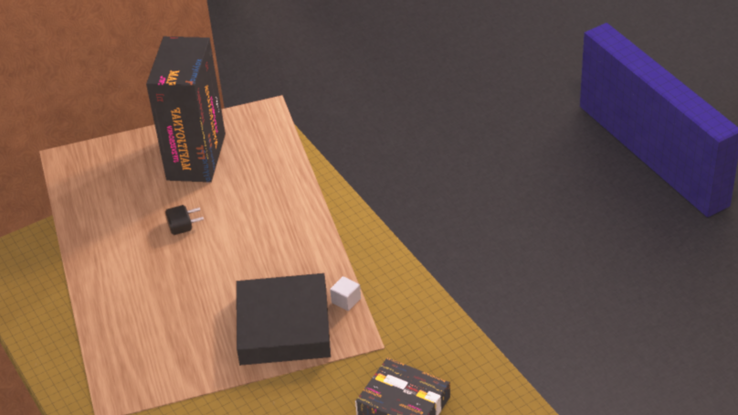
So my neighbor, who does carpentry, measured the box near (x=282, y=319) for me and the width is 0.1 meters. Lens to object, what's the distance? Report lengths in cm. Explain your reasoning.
Physical size = 10.0 cm (your figure)
Endpoints: (237, 323), (327, 315)
Size in the image = sqrt((327 - 237)^2 + (323 - 315)^2) = 90 px
Focal length: about 1480 px
Distance = focal length * physical size / size in the image = 1480 * 10.0 / 90 = 164.4 cm
